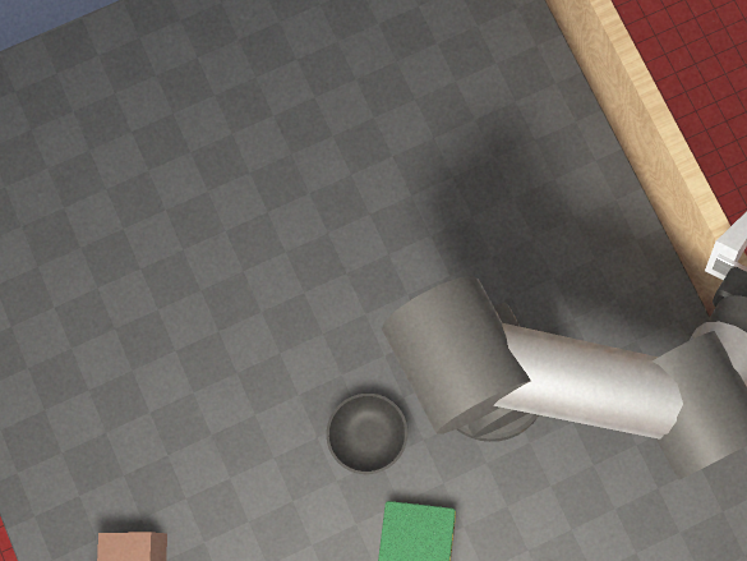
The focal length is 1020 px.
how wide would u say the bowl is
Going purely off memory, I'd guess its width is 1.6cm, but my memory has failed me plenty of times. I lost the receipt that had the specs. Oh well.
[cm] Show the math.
Depth ≈ 108.1 cm
Edges: (327, 433), (406, 433)
Apparent size = 406 − 327 = 79 px
Physical size = depth × apparent size / focal length = 108.1 × 79 / 1020 = 8.4 cm
